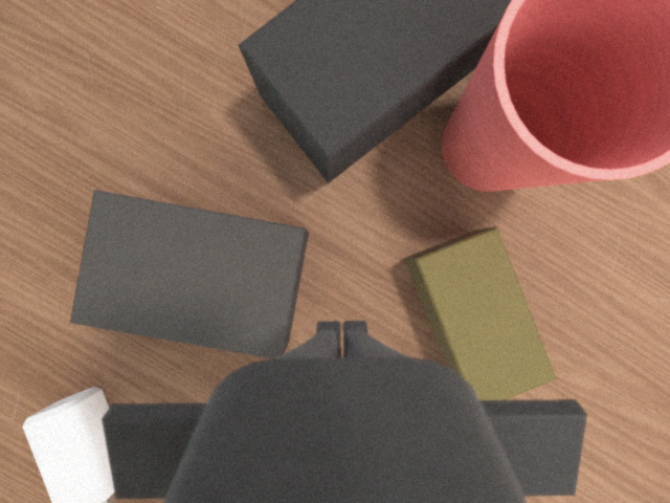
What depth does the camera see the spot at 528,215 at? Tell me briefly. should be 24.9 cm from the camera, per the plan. About 26.1 cm from the camera.
